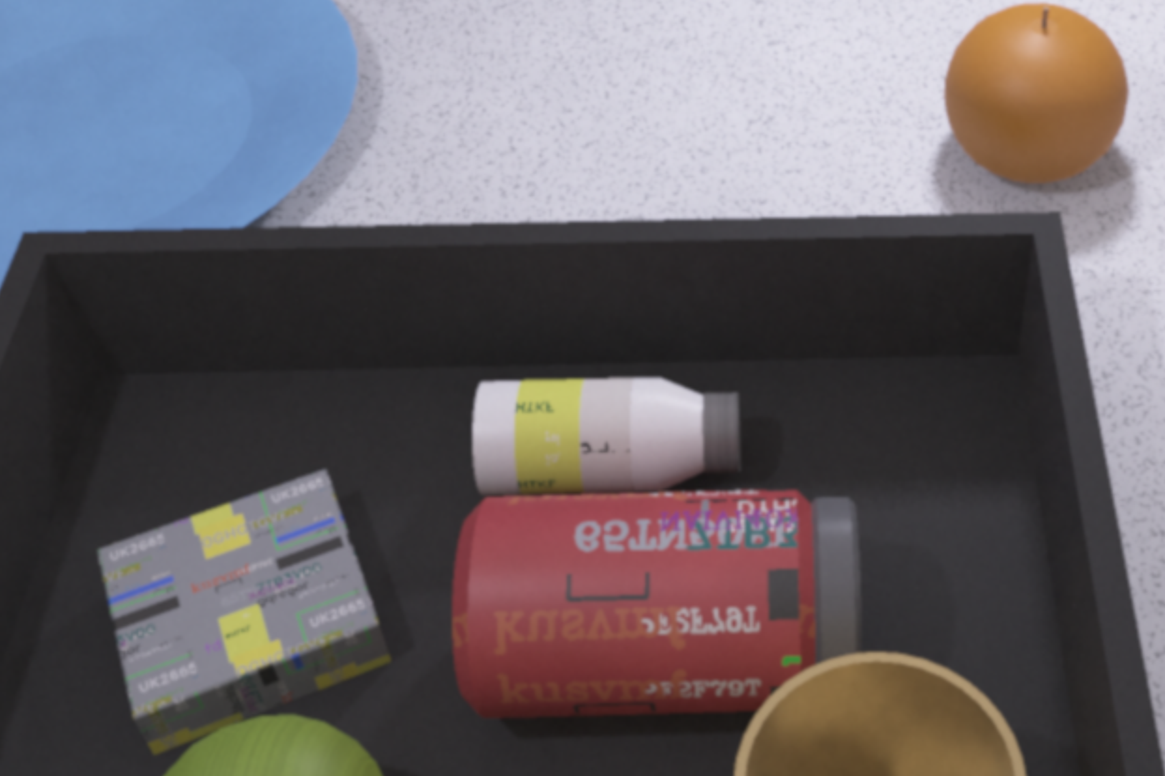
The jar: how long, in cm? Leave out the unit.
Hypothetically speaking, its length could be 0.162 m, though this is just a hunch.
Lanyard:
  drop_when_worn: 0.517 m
13
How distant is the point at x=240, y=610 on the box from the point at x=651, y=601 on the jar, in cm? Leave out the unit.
15.4
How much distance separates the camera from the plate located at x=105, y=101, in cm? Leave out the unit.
81.1
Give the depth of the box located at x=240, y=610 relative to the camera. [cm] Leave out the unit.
58.7
